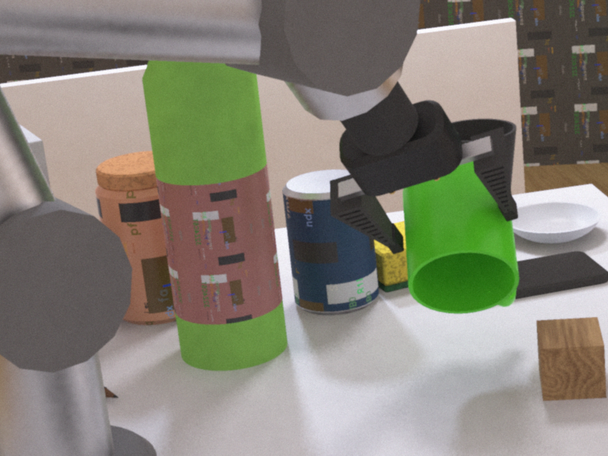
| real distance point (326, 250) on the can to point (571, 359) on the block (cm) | 26.2 |
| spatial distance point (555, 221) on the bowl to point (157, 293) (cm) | 40.1 |
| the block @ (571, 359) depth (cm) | 101.5 |
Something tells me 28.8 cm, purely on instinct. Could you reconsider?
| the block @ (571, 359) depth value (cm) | 101.5 |
